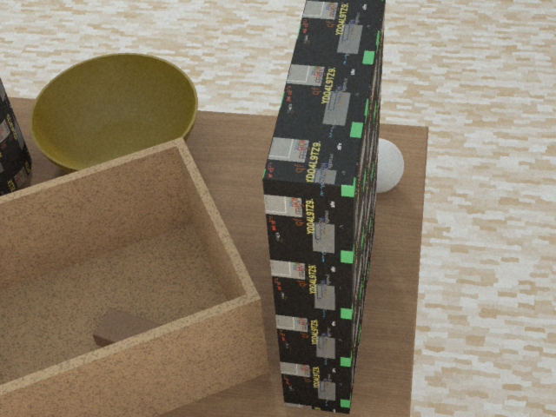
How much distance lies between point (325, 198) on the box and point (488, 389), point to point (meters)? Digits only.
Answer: 1.301
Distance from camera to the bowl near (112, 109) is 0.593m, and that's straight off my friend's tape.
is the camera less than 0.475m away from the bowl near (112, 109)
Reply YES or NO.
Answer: NO
